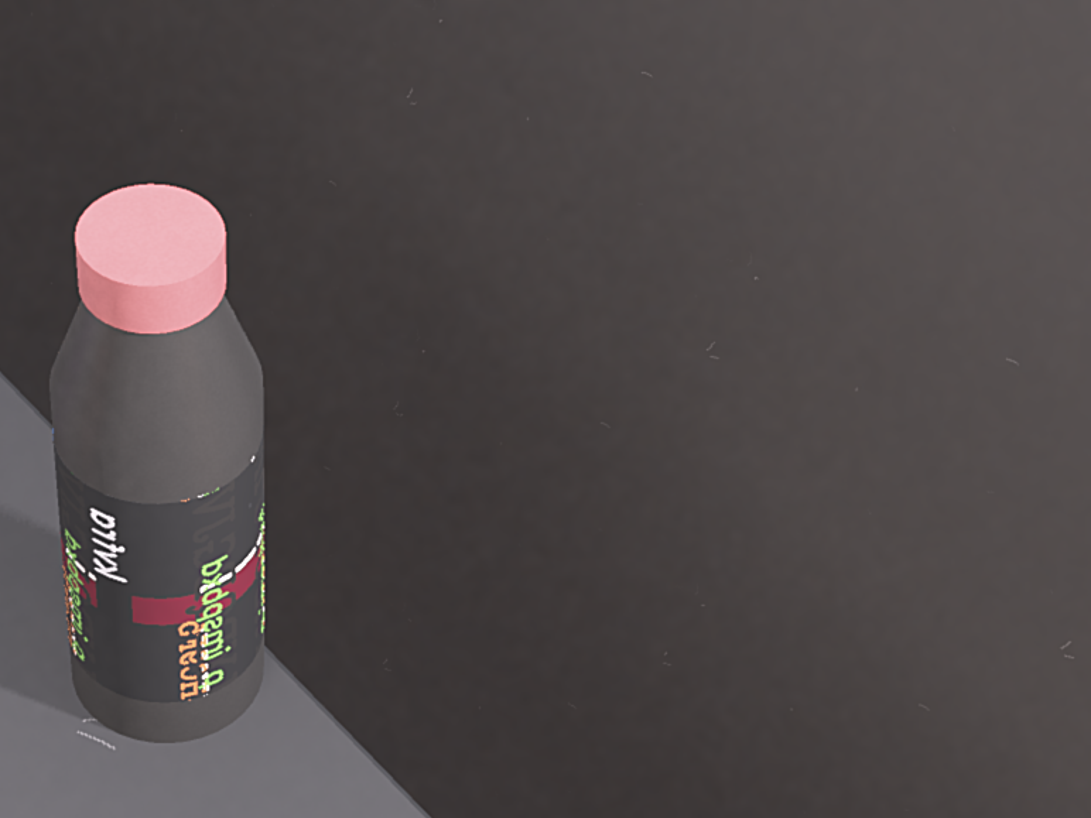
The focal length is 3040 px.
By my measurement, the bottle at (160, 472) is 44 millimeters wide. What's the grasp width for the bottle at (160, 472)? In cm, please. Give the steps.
Physical size ≈ 4.4 cm (your figure)
Answer: 4.4 cm
